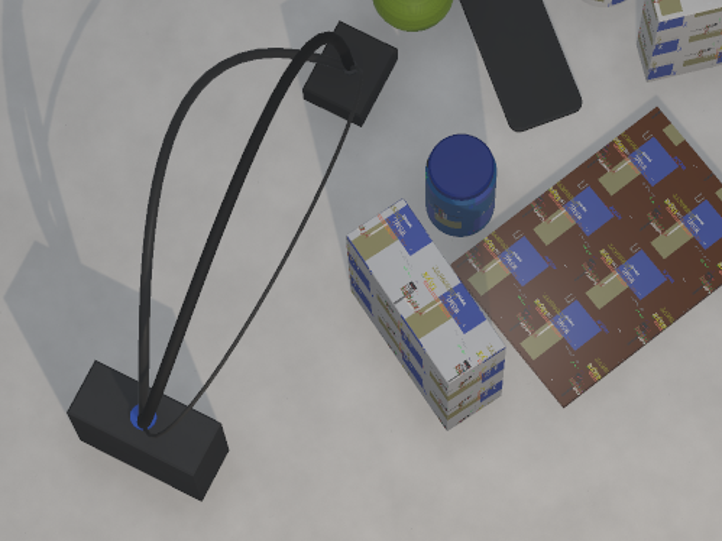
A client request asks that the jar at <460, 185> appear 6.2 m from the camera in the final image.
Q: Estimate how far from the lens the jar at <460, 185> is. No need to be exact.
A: Roughly 3.1 m.
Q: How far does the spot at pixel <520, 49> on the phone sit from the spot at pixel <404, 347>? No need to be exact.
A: Roughly 0.3 m.
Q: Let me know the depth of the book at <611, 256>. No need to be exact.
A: Roughly 3.3 m.
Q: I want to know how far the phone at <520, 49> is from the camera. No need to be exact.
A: Roughly 3.3 m.
